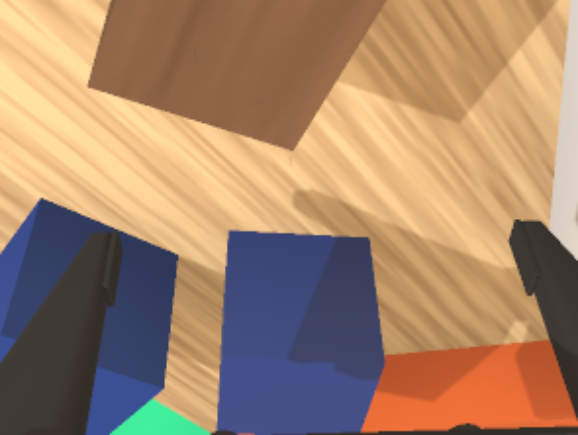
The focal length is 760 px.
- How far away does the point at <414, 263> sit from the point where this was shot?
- 225 millimetres.
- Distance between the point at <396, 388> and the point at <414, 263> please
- 51 millimetres.
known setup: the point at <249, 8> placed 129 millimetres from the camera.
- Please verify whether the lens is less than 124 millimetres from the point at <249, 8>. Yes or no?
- No.
